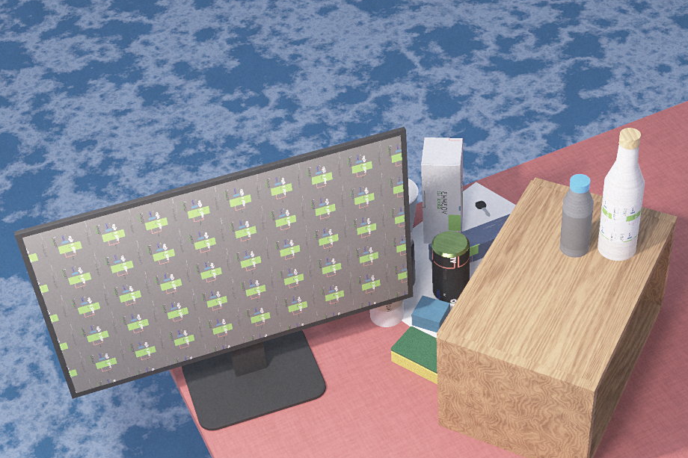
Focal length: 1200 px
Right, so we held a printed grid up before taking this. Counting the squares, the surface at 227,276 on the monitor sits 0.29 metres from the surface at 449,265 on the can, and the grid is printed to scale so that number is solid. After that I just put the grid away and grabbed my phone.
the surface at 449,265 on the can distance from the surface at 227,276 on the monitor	0.29 metres.
